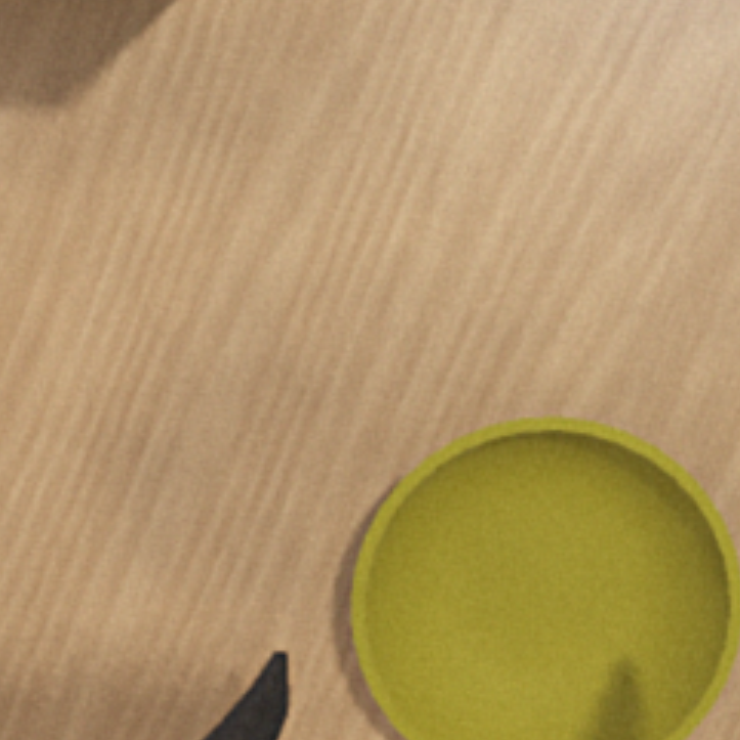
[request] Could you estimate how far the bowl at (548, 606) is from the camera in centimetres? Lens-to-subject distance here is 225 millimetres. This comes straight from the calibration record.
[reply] 22.5
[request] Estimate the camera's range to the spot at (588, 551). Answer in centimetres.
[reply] 22.2
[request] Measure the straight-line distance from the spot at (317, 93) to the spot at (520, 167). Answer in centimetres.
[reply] 5
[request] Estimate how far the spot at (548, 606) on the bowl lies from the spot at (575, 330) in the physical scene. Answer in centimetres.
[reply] 6.7
